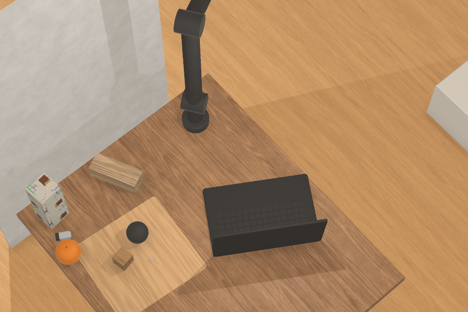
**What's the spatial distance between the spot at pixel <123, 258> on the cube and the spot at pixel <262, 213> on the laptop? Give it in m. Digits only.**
0.44

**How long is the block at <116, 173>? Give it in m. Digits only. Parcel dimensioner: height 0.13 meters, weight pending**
0.16

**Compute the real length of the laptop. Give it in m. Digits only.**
0.32

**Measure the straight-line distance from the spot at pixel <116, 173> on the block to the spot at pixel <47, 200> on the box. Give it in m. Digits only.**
0.27

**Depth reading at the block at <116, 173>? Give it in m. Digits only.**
3.35

